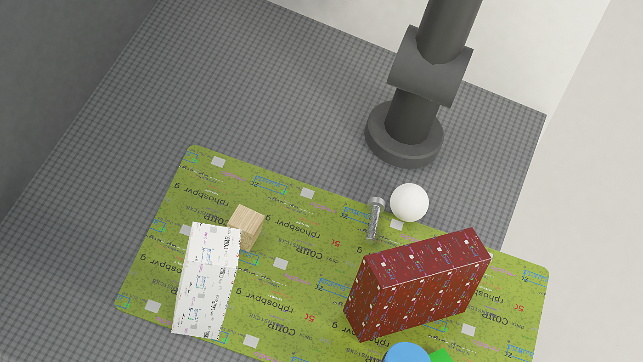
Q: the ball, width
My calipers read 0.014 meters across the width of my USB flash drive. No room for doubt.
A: Approximately 0.07 meters
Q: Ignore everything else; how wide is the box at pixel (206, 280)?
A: Approximately 0.08 meters
